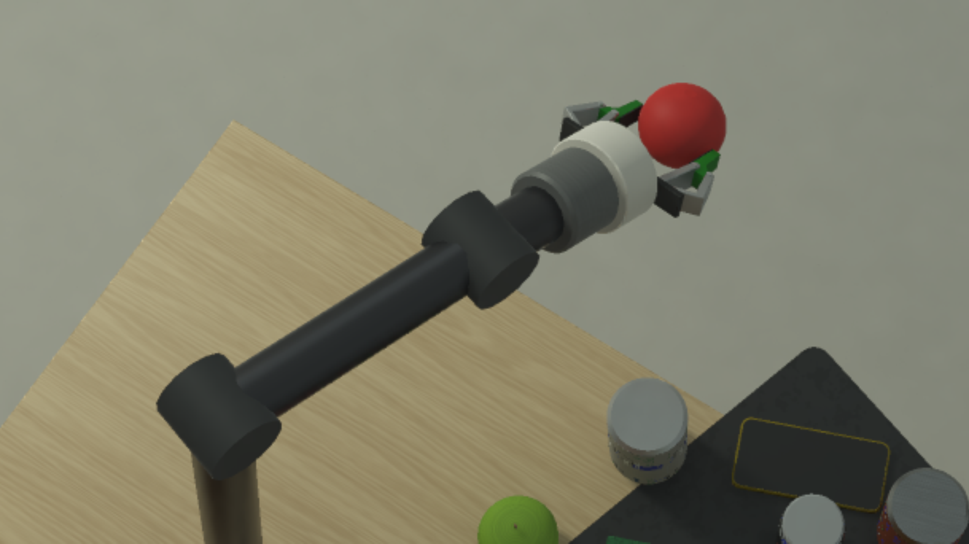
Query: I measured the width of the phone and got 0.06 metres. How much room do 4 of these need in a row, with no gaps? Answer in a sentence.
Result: That comes to 0.24 metres.
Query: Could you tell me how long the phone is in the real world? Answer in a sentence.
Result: It's 0.14 metres long.
